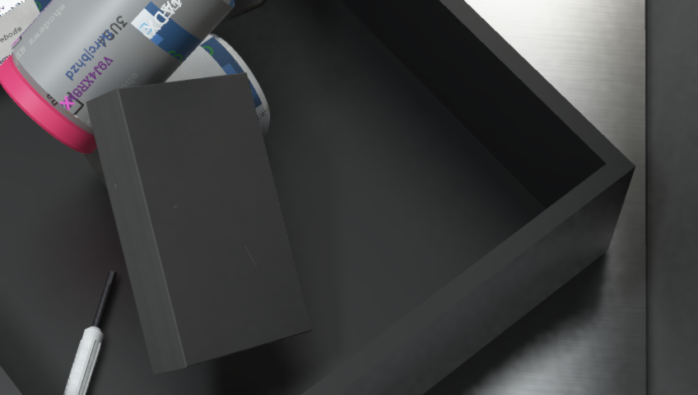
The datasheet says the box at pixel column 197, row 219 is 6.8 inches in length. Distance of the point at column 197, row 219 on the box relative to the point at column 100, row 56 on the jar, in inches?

About 4.6 inches.

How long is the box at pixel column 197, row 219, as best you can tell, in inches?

6.8 inches.

